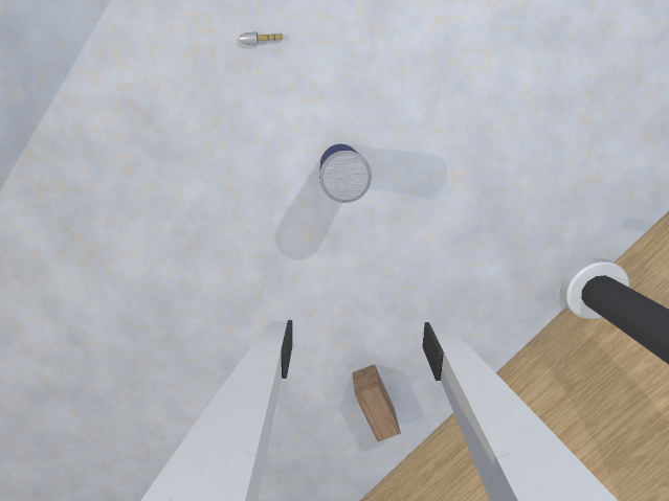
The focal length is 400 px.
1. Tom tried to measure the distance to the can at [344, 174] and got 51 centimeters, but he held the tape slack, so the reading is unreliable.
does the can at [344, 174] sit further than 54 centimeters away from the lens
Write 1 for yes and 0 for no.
0
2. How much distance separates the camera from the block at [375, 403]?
approximately 58 centimeters
